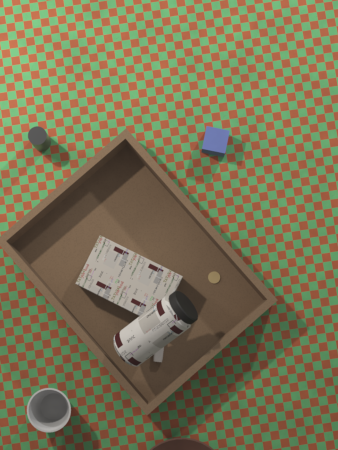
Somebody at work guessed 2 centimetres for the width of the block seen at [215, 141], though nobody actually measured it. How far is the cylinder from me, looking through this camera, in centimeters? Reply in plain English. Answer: The depth of the cylinder is 190 centimetres.
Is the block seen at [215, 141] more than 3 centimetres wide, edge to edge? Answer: yes
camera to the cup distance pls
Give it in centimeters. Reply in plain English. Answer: The cup has a depth from the camera of 193 centimetres.
